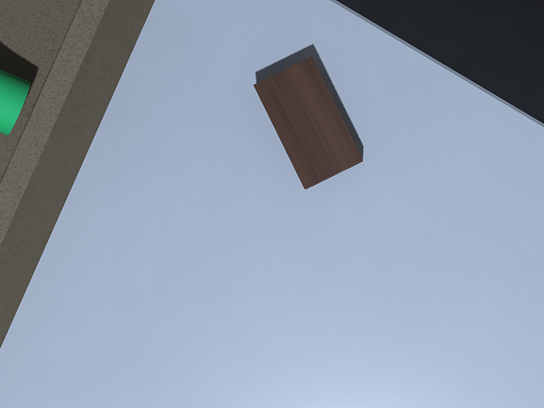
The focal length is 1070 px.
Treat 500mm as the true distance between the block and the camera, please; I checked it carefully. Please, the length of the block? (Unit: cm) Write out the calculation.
Distance from the camera = 50.0 cm (your figure)
Edge pixels: (282, 70), (333, 175)
Apparent span = sqrt((333 - 282)^2 + (175 - 70)^2) = 117 px
Real span = distance from the camera * apparent span / focal length = 50.0 * 117 / 1070 = 5.5 cm
